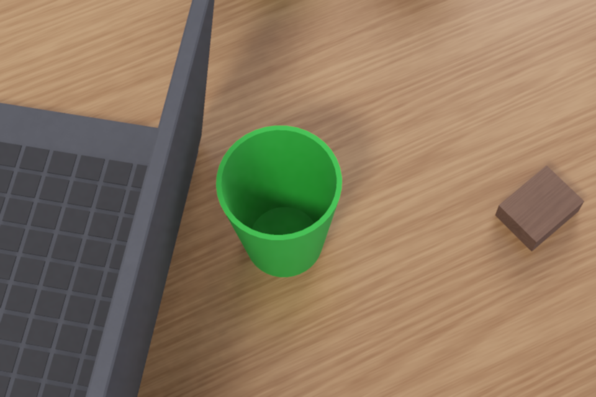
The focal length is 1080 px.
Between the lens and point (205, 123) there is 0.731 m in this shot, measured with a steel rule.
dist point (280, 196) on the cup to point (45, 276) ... 0.156 m
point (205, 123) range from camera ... 0.731 m
